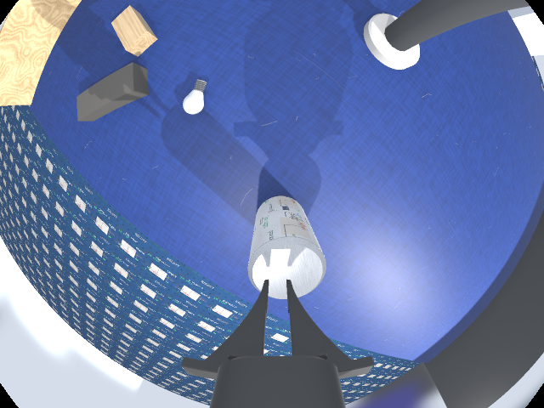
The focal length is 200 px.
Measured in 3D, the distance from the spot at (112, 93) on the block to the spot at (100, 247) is 1798 millimetres.
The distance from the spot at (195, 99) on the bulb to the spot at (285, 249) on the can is 191 millimetres.
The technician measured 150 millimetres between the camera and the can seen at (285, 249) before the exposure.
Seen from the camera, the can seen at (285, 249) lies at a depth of 150 millimetres.
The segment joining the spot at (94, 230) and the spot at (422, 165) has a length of 2032 millimetres.
